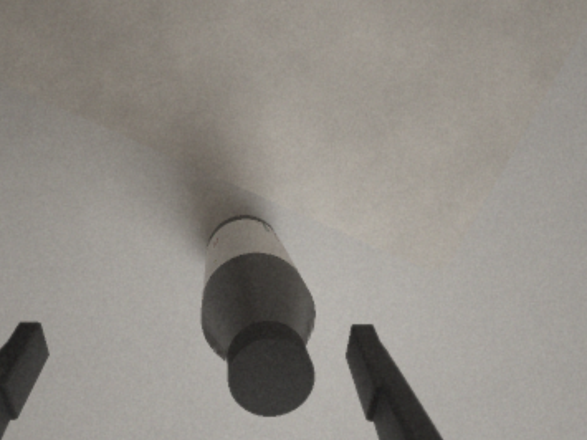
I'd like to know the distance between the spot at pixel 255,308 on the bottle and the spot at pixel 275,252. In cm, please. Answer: Around 5 centimeters, point to point.
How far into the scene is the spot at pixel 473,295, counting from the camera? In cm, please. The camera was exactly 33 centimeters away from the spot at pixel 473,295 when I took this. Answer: I'll go with the given 33 centimeters.
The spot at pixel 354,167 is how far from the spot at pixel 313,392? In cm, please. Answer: I get 17.4 centimeters.
